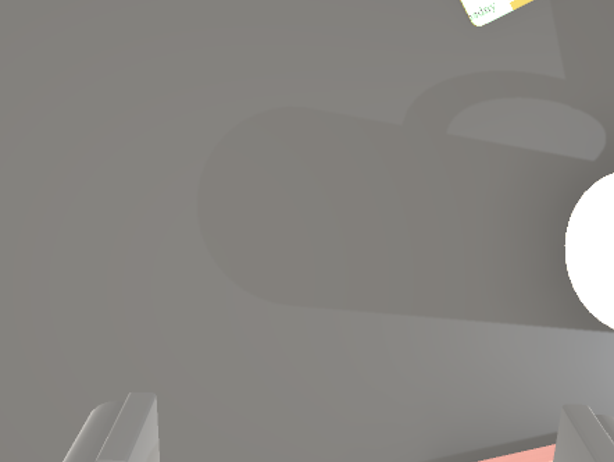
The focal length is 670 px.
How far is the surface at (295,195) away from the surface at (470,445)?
approx 11.6 cm
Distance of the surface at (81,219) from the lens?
It's roughly 23.2 cm from the lens.
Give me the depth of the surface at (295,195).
Around 24.7 cm.
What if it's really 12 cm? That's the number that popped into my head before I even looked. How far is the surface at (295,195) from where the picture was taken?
Close to 24.7 cm.
